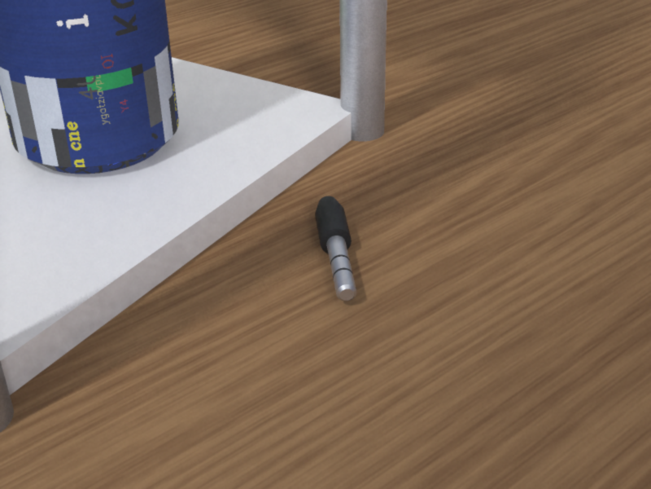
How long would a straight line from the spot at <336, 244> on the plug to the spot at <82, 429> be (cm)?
10.1 cm
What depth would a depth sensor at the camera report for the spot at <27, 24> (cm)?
29.9 cm
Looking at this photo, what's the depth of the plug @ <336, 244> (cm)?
30 cm
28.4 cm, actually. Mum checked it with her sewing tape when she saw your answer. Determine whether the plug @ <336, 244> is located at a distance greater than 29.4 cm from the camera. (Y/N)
N
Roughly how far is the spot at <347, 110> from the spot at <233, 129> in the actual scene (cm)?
4.5 cm
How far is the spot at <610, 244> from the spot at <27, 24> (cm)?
19.7 cm
